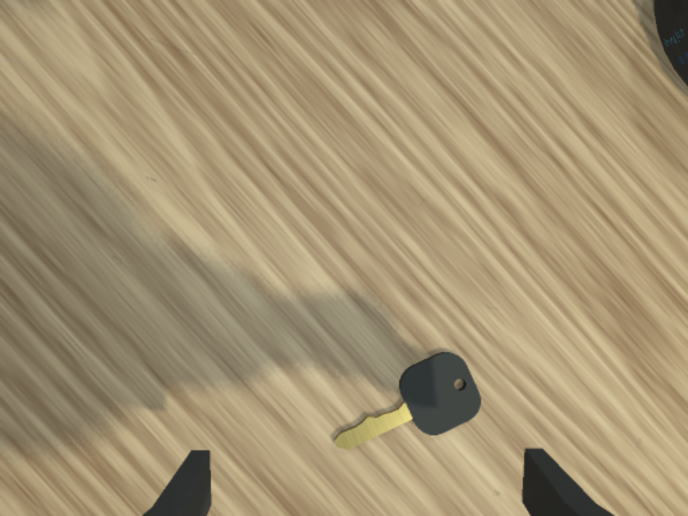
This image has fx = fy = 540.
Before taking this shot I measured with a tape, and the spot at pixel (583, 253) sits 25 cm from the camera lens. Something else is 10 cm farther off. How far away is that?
35 cm
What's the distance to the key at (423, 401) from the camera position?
23.5 cm
